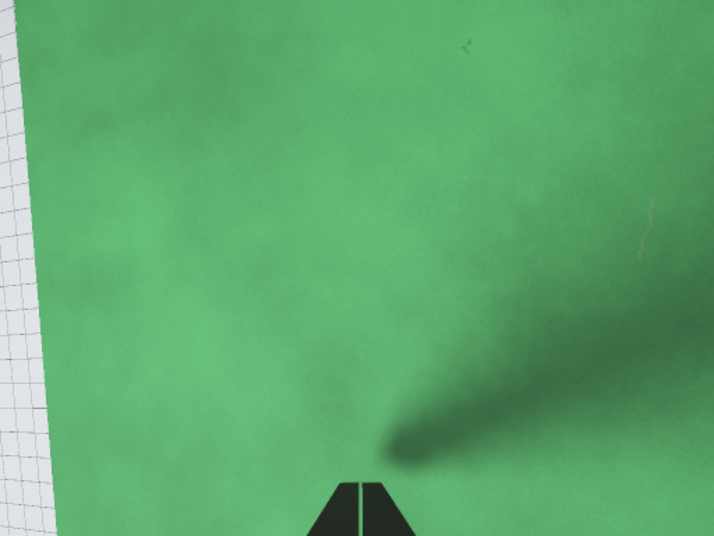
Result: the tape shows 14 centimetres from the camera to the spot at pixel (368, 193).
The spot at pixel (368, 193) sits 14 centimetres from the camera.
